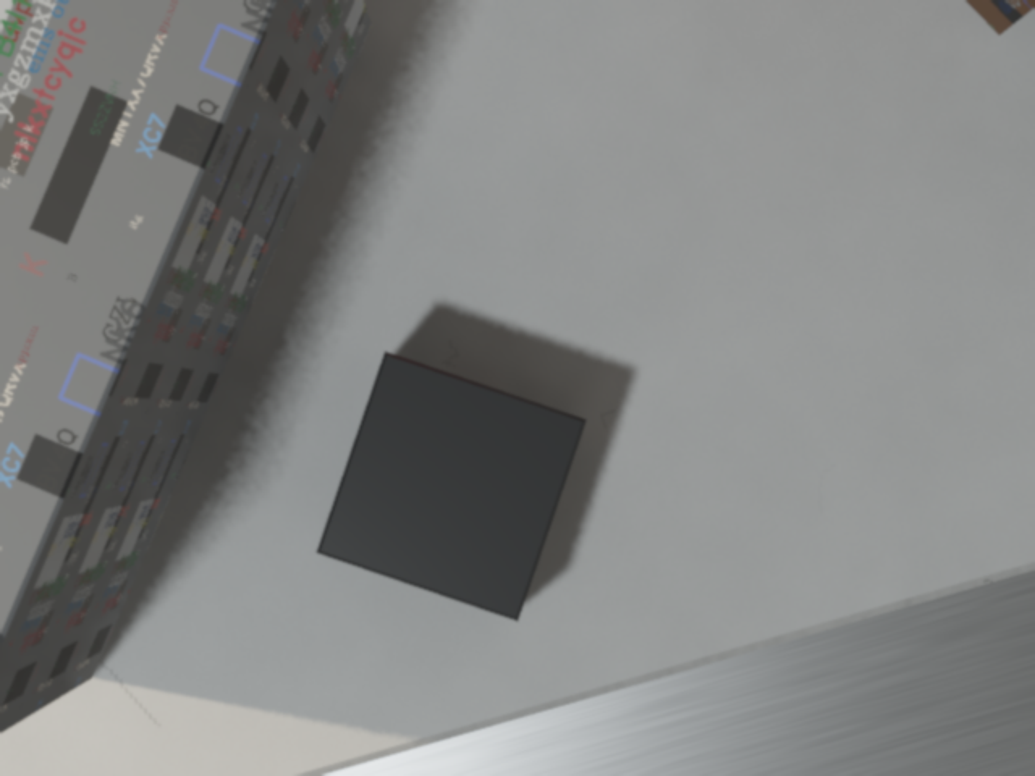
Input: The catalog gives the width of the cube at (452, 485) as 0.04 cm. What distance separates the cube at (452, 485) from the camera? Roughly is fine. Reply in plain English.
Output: Its depth is about 0.72 m.
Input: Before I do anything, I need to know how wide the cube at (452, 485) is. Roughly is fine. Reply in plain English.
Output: I think there's been a mix-up: it looks like 0.04 m, not 0.04 cm.
